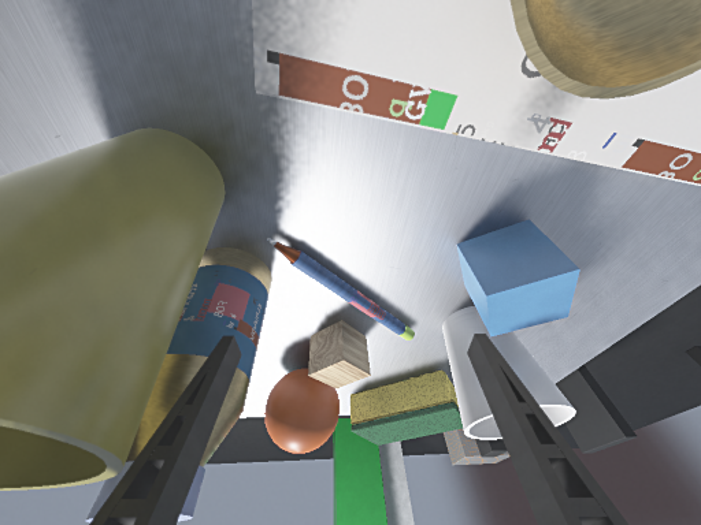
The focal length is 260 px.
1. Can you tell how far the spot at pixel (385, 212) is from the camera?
14.4 centimetres
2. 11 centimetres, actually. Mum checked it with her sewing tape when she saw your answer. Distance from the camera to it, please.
11 centimetres
